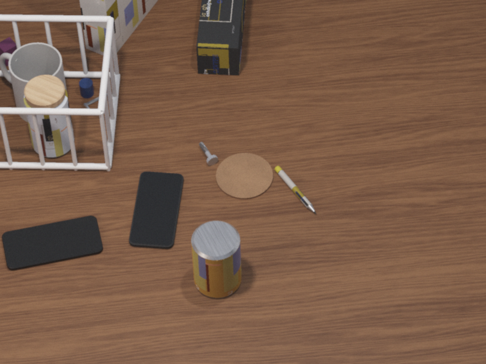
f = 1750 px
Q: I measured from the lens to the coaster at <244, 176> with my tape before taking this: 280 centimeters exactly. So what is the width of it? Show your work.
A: Distance = 280.0 cm, as given
Edges: (216, 176), (272, 176)
Size in pixels = 272 − 216 = 56 px
True size = distance × size in pixels / focal length = 280.0 × 56 / 1750 = 9.0 cm
